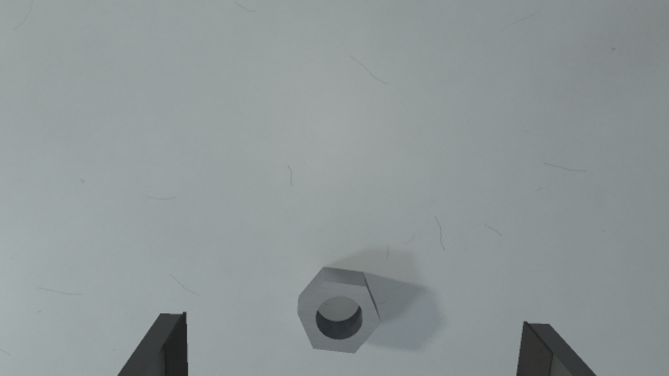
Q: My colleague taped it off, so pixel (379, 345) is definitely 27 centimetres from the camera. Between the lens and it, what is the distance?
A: The stated value is 27 centimetres.
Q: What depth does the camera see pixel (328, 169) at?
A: The depth is 24.8 centimetres.
